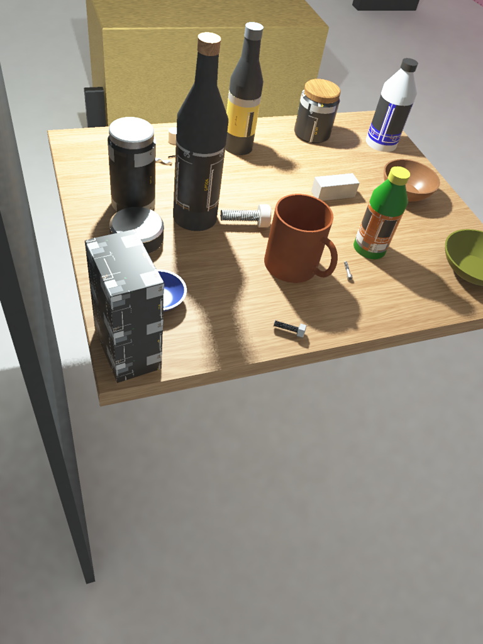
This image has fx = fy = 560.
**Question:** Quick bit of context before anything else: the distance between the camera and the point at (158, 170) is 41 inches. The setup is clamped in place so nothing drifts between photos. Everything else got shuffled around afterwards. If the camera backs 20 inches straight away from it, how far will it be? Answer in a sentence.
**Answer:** That would be 61 inches.

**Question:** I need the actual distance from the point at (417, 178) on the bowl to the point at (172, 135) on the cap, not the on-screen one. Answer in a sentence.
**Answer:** I get 19.2 inches.

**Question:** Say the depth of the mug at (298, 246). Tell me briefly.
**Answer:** Depth: 33 inches.

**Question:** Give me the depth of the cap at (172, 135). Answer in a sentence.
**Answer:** It's 42.8 inches away.

